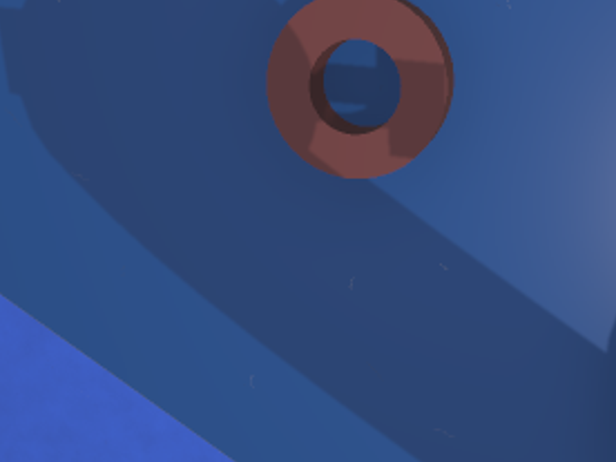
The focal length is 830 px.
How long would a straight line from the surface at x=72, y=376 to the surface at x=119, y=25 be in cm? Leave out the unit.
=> 117.4
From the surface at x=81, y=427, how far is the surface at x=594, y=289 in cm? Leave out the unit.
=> 127.3
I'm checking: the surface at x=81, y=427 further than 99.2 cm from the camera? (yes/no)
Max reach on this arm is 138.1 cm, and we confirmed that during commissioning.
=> Yes
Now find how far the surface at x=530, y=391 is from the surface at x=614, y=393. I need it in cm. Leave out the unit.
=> 3.1
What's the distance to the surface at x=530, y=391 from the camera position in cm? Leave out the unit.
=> 31.2
